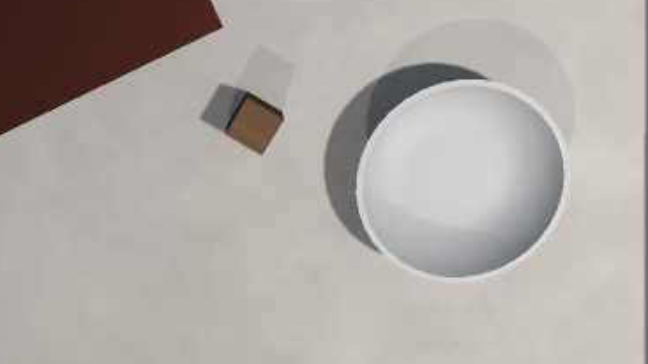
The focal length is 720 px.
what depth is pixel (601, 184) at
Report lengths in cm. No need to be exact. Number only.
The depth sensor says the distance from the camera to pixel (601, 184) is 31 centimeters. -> 31
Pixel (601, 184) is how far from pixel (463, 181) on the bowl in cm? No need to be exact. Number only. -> 6
